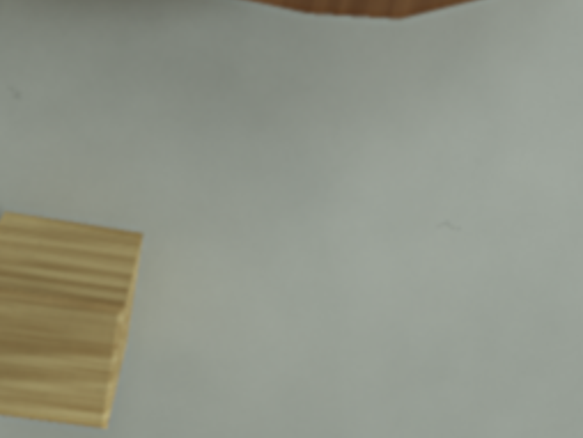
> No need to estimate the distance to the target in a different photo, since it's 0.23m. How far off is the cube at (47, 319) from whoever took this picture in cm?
12.6cm from the camera.
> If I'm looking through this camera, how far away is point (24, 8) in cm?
Maybe 12.7cm.
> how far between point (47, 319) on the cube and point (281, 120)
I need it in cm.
The distance is about 5.3cm.
